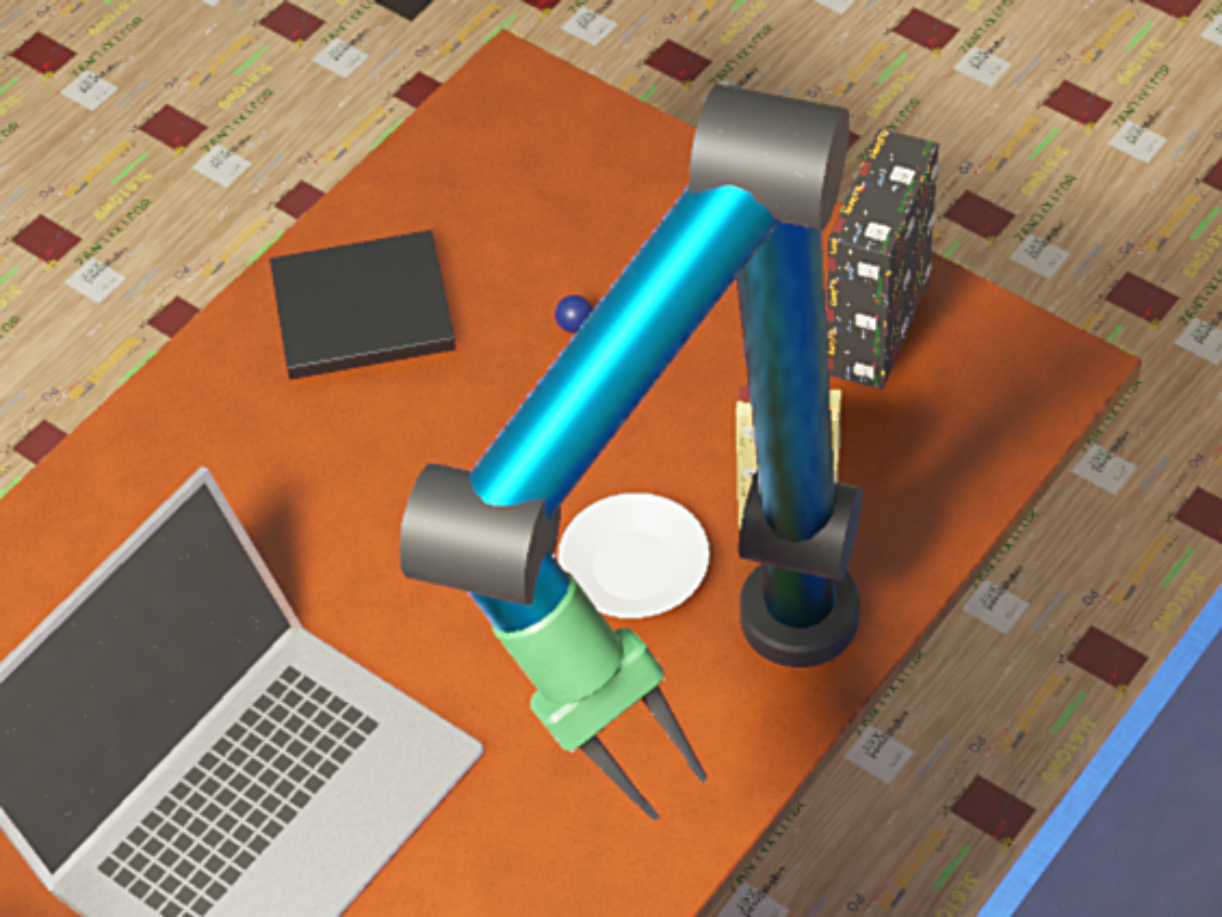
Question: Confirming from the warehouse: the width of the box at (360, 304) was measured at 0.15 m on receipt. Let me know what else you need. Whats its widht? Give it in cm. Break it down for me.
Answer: True span ~ 15.0 cm (your figure)
So the width is 15.0 cm.
